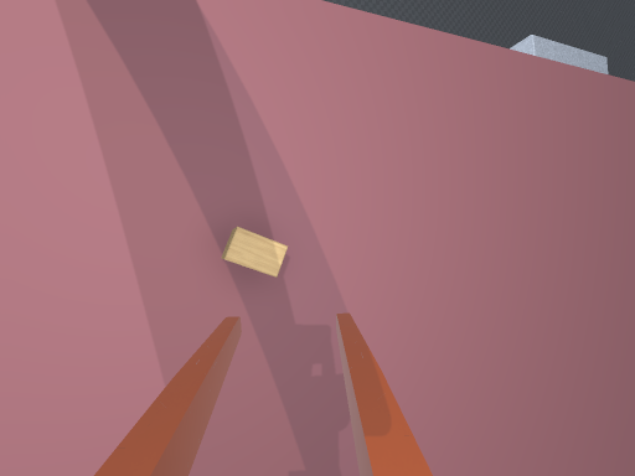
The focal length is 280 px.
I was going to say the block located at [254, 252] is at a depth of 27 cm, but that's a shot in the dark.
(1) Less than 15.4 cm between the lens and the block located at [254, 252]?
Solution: Nope
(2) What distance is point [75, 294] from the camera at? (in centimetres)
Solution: 22.8
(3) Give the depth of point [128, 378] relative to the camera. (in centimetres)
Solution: 23.9
